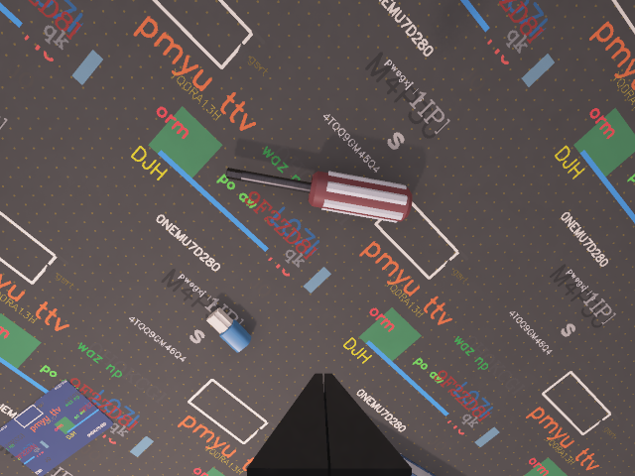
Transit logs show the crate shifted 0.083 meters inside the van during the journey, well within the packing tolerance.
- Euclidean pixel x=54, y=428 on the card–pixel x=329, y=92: 0.342 meters
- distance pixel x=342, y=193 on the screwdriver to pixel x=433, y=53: 0.11 meters
